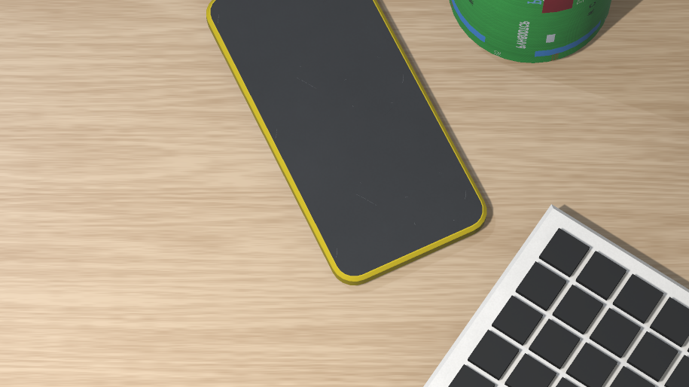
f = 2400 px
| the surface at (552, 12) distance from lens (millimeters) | 1049 |
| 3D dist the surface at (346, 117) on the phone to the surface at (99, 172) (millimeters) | 114 |
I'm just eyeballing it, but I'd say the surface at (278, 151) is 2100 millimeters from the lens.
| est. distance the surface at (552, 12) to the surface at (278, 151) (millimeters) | 138 |
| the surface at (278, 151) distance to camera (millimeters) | 1078 |
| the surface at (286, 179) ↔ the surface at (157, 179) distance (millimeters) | 58 |
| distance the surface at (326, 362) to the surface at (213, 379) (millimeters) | 50 |
